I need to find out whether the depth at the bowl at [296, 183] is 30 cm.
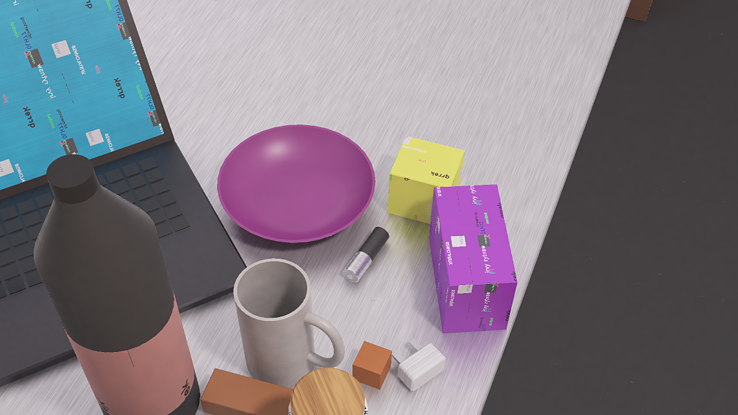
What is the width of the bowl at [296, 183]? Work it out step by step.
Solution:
Distance from the camera: about 99.3 cm
Opposite edges: (217, 183), (374, 183)
Apparent size = 374 - 217 = 157 px
Focal length: about 940 px
Real size = distance from the camera * apparent size / focal length = 99.3 * 157 / 940 = 16.6 cm
